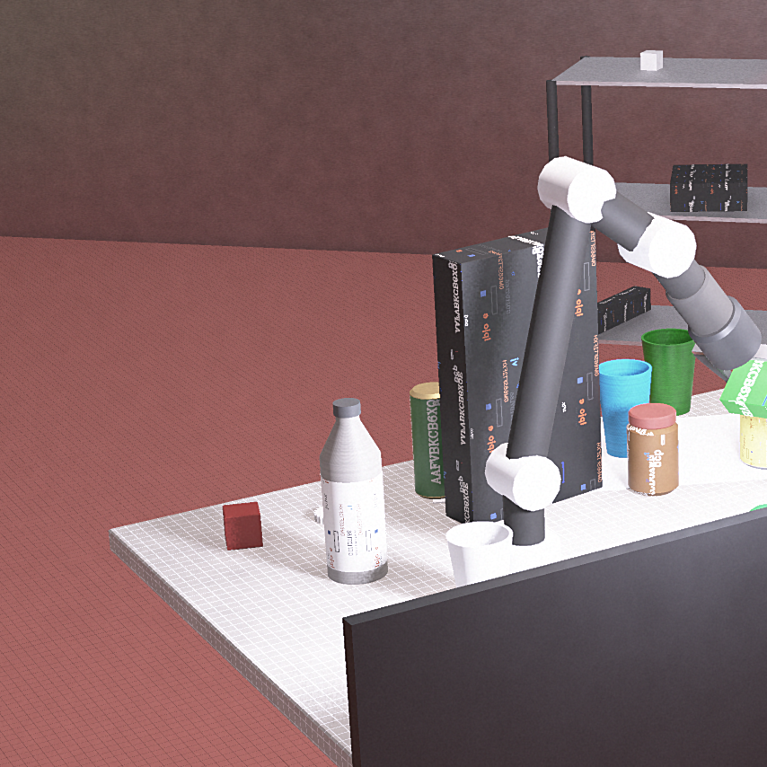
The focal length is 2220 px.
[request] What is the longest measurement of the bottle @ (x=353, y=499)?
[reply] 21 centimetres or so.
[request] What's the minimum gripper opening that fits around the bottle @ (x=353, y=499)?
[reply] About 7 centimetres.
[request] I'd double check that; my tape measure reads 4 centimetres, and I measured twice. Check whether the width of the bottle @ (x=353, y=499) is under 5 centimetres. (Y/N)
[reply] Y.
